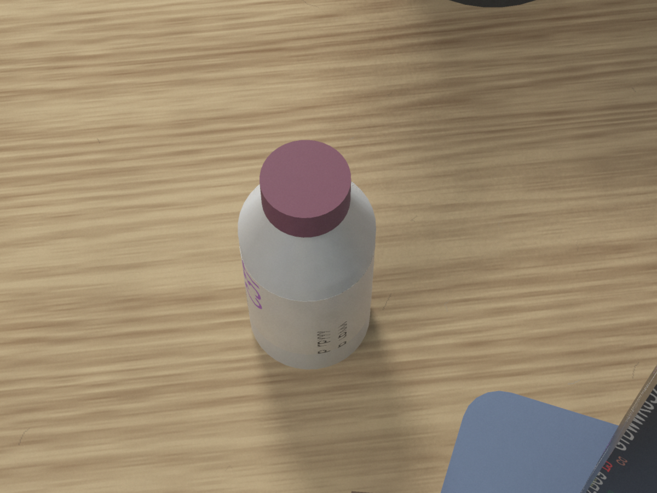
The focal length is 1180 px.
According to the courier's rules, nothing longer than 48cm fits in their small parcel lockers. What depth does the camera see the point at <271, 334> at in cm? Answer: 45
